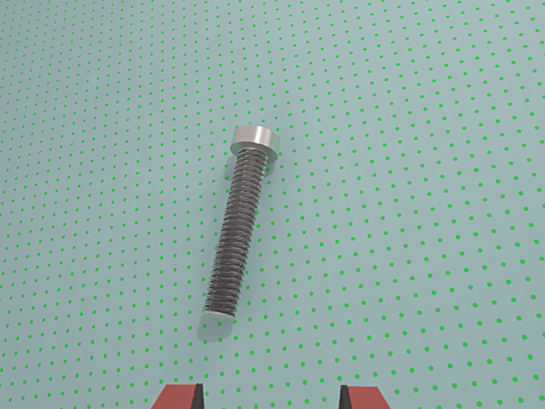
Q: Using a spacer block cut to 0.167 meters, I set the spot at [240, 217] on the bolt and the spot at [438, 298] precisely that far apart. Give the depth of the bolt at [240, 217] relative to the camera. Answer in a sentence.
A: That's 0.407 meters.
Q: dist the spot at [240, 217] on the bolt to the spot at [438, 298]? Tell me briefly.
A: Straight line: 0.167 meters.
